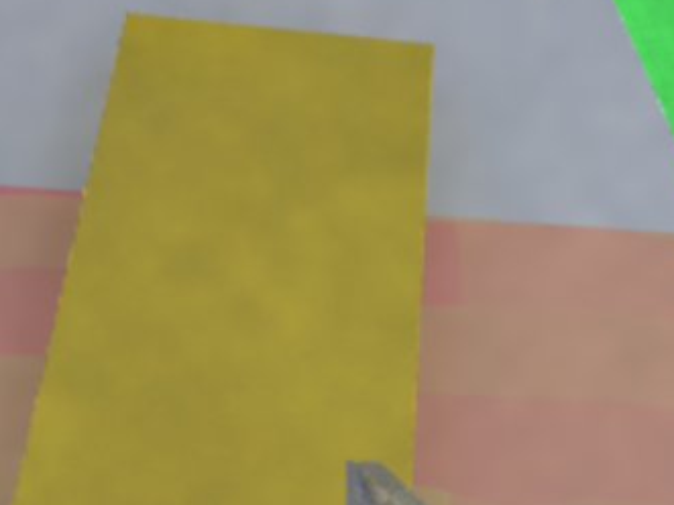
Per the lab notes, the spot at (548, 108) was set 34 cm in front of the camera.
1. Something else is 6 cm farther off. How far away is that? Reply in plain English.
That would be 40 cm.
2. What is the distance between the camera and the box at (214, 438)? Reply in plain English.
The z-distance from the camera to the box at (214, 438) is 24 cm.
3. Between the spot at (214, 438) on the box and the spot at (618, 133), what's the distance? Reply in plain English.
In the real scene, the spot at (214, 438) on the box and the spot at (618, 133) are separated by 19.4 cm, point to point.
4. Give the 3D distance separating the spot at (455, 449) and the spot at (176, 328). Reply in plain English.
The vector from the spot at (455, 449) to the spot at (176, 328) has a length of 9.6 cm.
